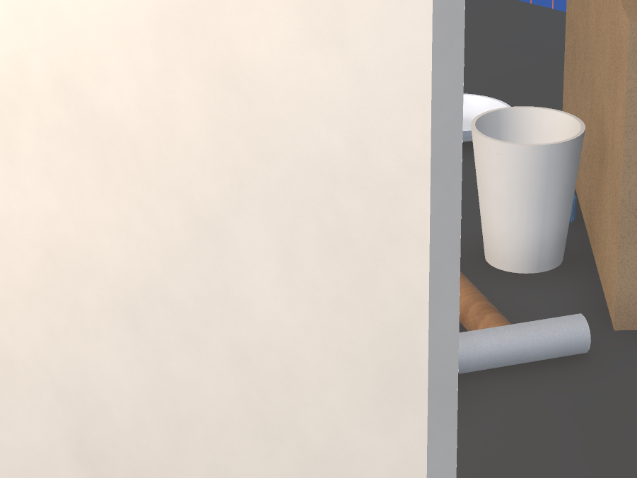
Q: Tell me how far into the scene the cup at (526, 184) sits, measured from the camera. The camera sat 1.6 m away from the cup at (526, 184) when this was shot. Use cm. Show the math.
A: Distance from the camera ~ 160.0 cm, as given
No estimate is needed, so the answer is 160.0 cm.
